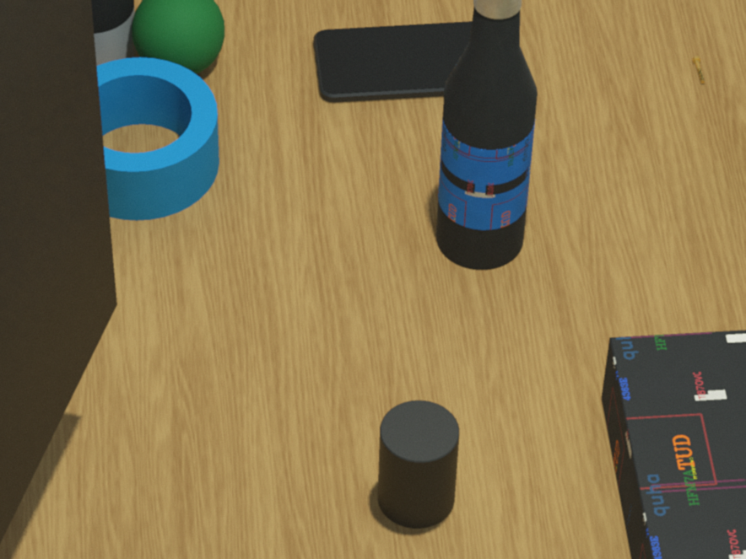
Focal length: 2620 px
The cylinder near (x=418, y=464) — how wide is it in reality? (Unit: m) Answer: roughly 0.05 meters
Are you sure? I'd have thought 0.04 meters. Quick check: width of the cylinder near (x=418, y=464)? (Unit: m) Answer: roughly 0.05 meters
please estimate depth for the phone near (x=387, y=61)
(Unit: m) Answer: roughly 1.88 meters
